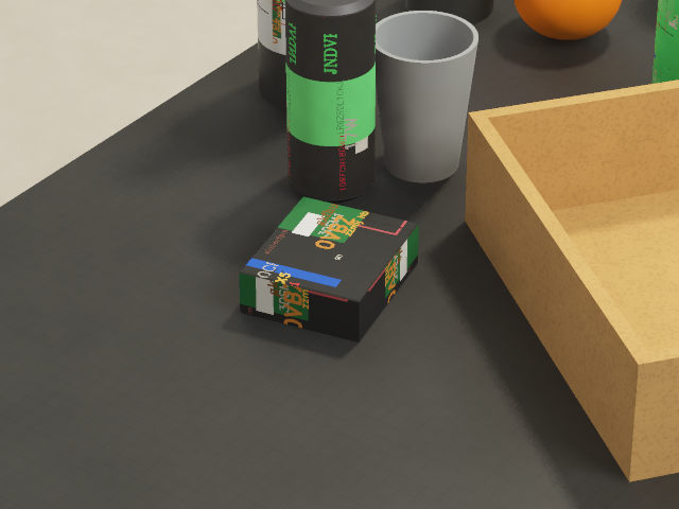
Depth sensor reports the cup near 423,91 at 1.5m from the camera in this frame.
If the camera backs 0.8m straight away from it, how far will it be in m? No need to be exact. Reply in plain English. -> It works out to 2.3m.
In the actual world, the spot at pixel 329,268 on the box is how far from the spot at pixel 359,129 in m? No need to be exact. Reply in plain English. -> Straight line: 0.1m.
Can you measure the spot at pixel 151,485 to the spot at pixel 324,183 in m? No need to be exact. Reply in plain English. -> I get 0.3m.
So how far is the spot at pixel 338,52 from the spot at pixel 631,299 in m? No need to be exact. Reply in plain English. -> It comes to 0.2m.
